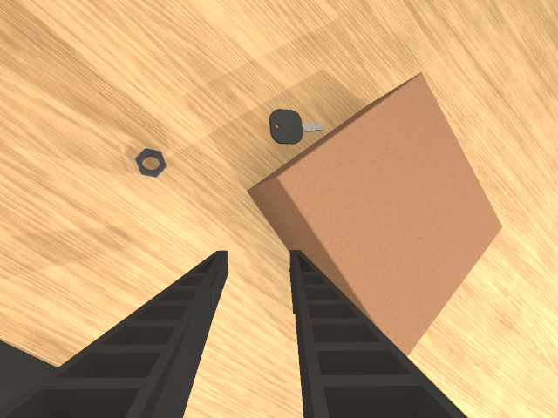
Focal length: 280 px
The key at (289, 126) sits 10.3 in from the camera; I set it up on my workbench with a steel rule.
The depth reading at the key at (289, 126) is 10.3 in.
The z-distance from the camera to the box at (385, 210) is 8.5 in.
